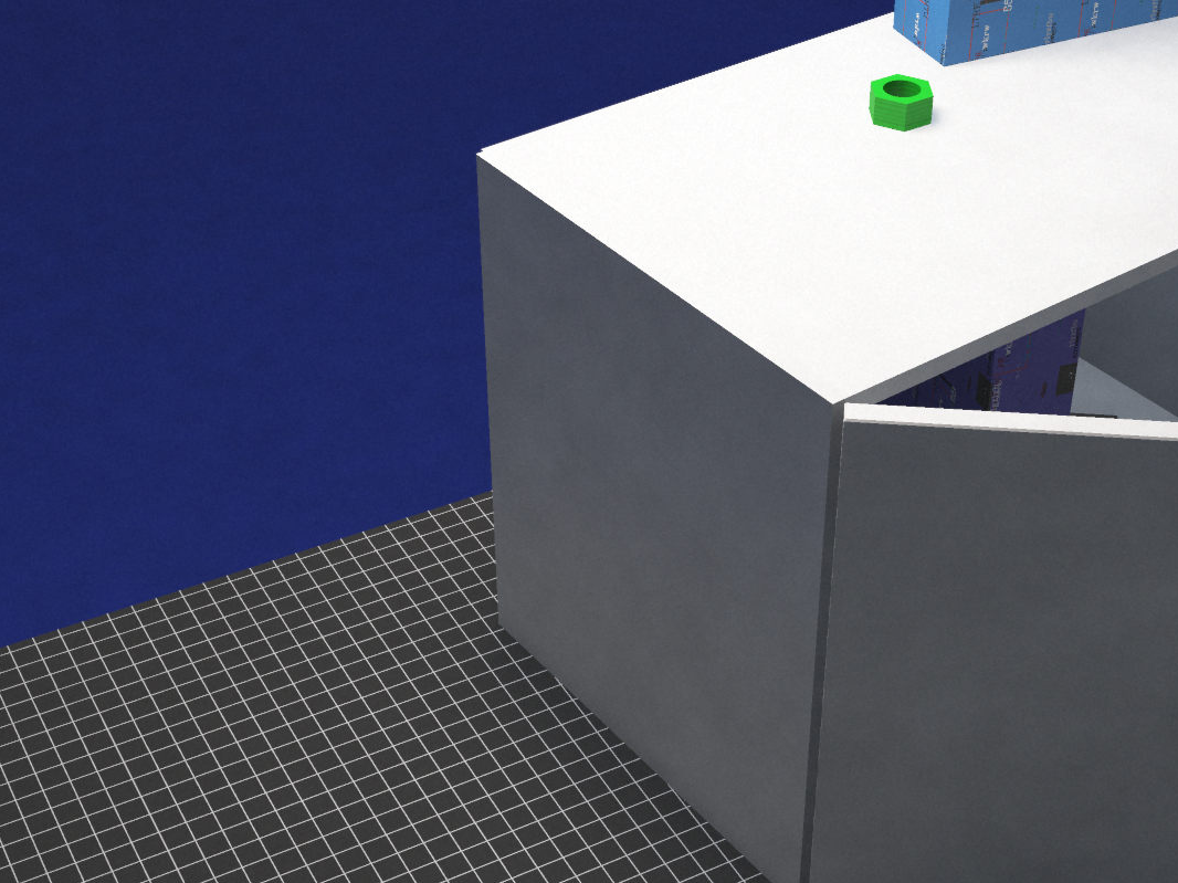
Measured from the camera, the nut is 1138 mm away.
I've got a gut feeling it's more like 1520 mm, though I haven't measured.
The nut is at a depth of 1138 mm.
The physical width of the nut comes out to 34 mm.
